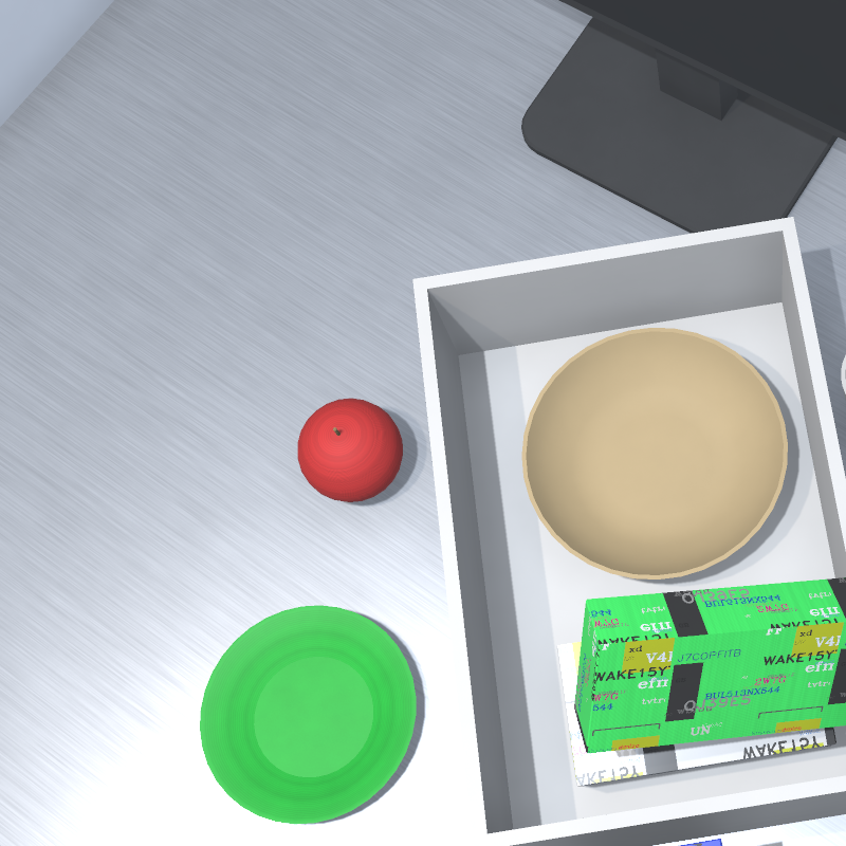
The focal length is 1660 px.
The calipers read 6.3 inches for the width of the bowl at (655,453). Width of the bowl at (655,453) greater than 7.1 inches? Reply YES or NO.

NO.

